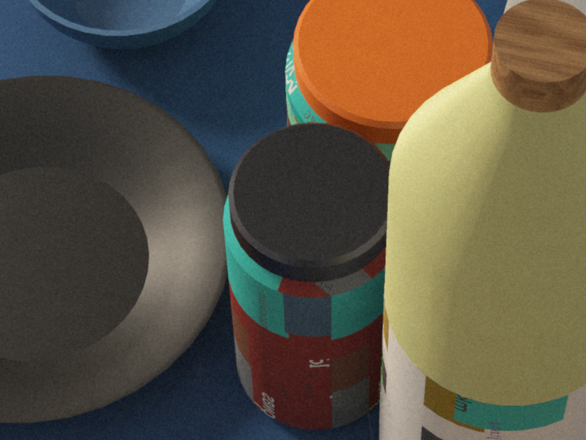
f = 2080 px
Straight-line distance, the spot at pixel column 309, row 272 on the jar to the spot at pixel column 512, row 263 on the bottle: 136 mm.
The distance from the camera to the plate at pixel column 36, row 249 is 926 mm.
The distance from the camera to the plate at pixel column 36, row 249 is 926 mm.
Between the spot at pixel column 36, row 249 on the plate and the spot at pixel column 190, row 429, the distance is 112 mm.
